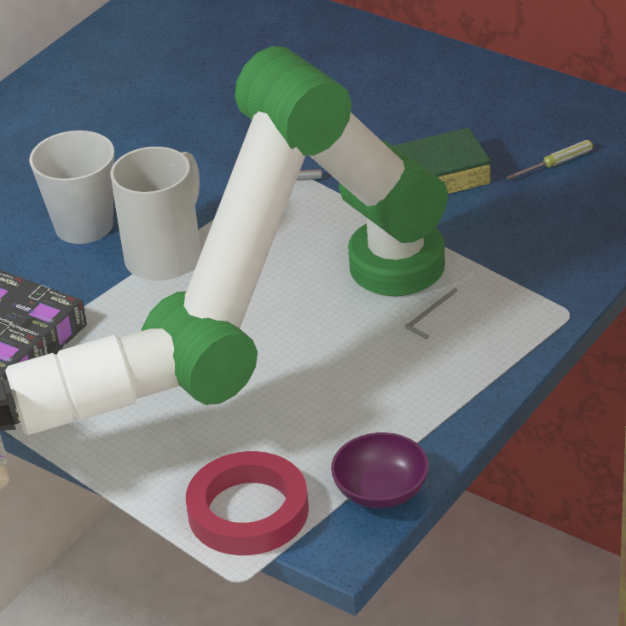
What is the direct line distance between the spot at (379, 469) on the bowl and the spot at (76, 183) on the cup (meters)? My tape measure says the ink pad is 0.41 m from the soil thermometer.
About 0.49 m apart.
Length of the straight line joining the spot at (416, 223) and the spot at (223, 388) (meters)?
0.3 m or so.
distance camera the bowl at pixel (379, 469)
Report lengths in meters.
1.99 m, roughly.
